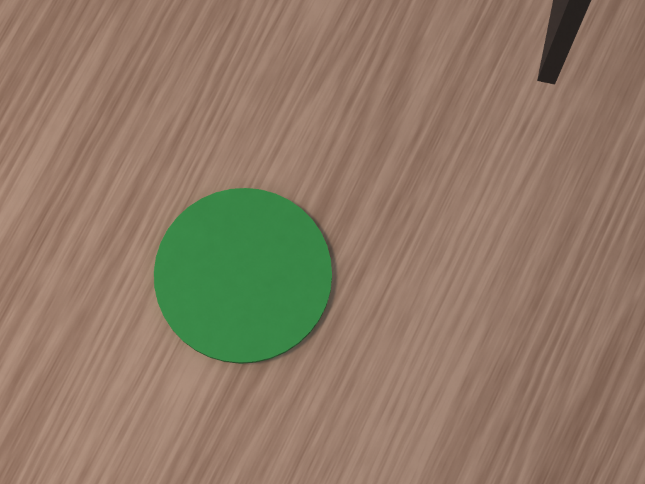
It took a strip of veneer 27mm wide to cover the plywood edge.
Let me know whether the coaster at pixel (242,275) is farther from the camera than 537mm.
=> Yes.
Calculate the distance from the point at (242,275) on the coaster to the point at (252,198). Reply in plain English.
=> It's about 40mm.
